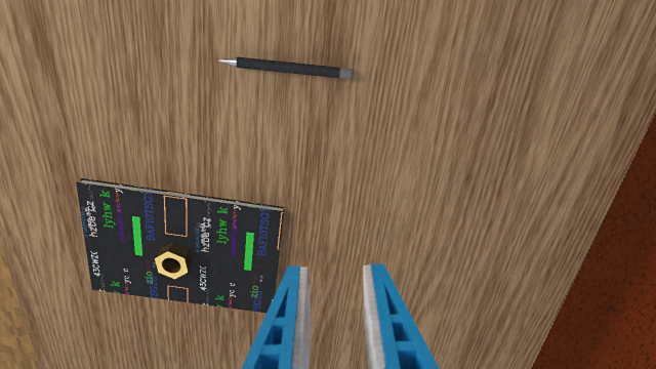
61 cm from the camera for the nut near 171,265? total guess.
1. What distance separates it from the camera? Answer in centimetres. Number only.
47.4
